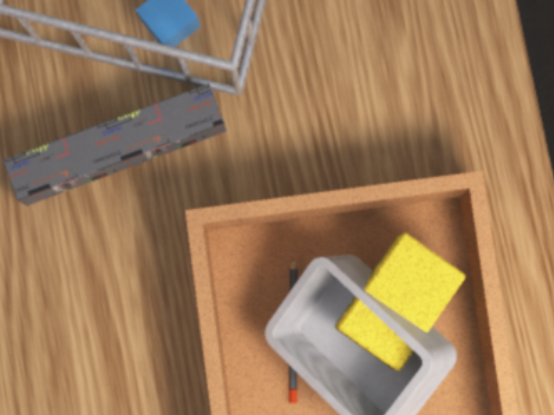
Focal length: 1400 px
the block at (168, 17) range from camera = 126.8 cm.
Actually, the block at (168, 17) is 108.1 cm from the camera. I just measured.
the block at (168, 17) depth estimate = 108.1 cm.
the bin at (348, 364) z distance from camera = 106.1 cm.
